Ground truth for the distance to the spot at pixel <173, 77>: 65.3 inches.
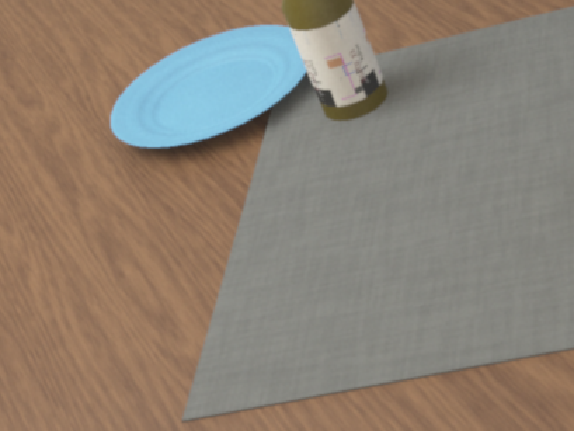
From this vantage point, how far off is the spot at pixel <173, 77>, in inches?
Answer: 65.3 inches, going by the figure you gave.
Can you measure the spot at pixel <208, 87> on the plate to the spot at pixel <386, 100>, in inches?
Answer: I get 9.3 inches.
